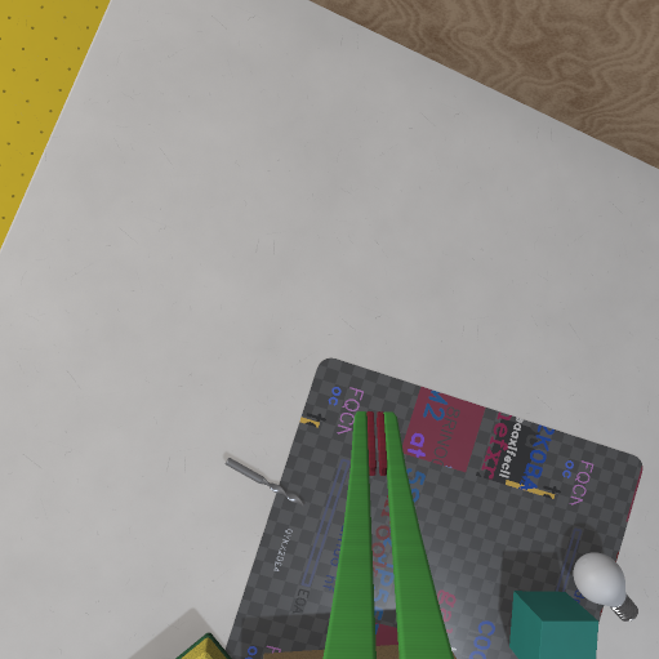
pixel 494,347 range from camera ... 42.5 centimetres
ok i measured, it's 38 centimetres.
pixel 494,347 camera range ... 38 centimetres
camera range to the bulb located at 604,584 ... 35.7 centimetres
